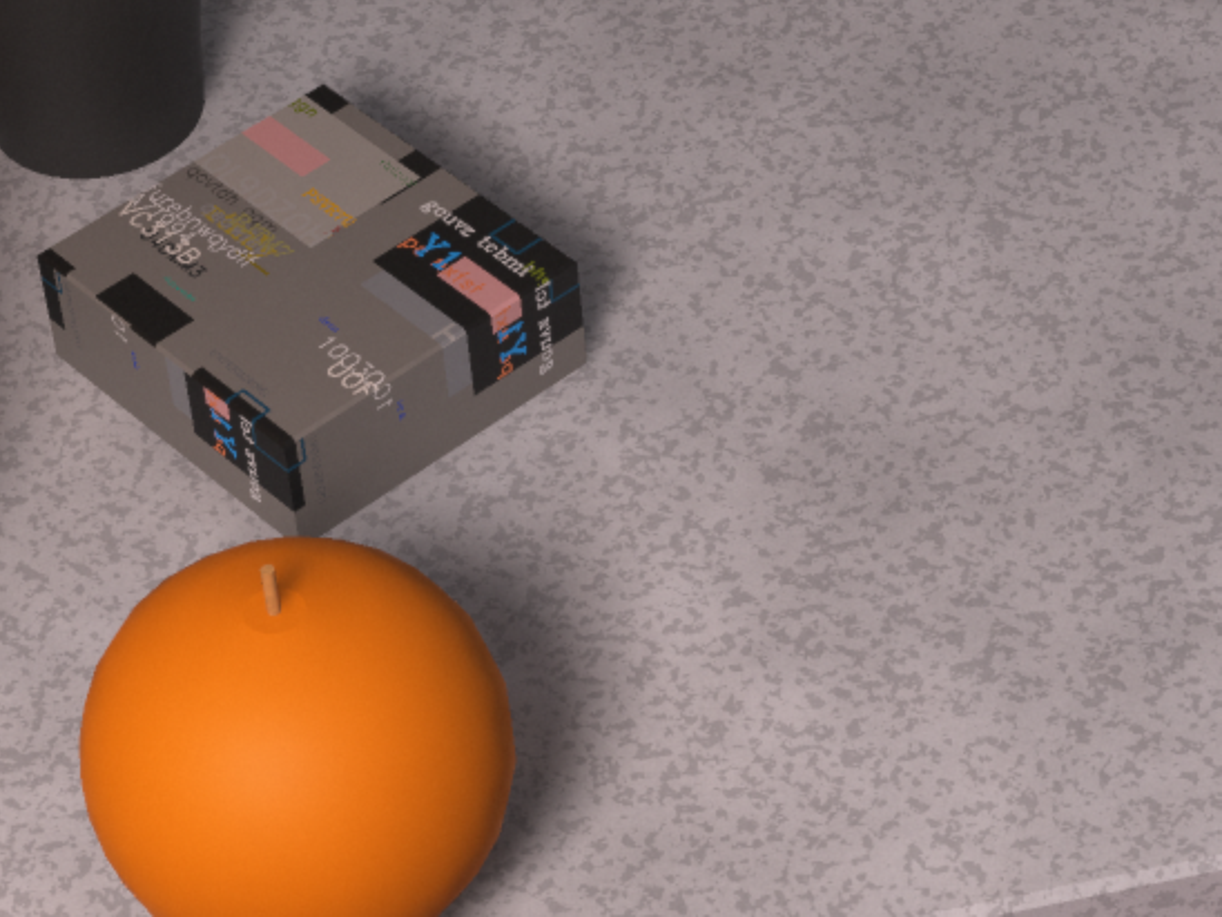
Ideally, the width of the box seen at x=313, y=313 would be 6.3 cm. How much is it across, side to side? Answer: 8.3 cm
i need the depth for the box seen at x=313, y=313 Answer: 95.8 cm
